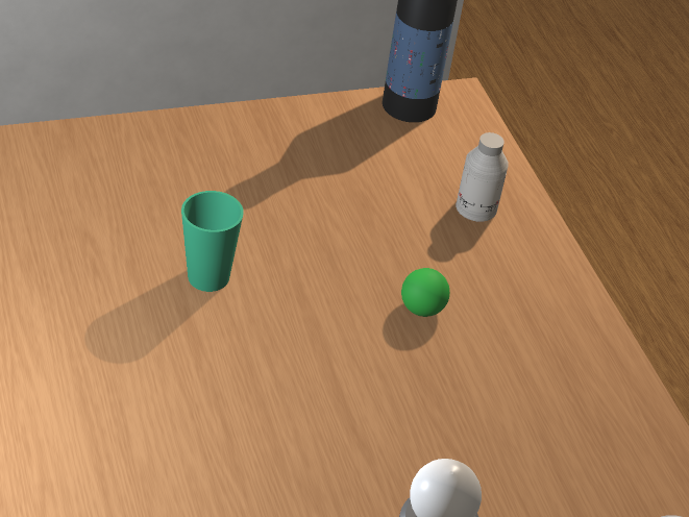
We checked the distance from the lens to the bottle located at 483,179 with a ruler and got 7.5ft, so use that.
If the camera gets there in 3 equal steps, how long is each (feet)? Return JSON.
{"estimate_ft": 2.5}
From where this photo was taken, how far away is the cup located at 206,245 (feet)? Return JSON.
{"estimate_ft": 6.8}
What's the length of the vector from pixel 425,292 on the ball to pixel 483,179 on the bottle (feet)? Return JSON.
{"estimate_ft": 0.9}
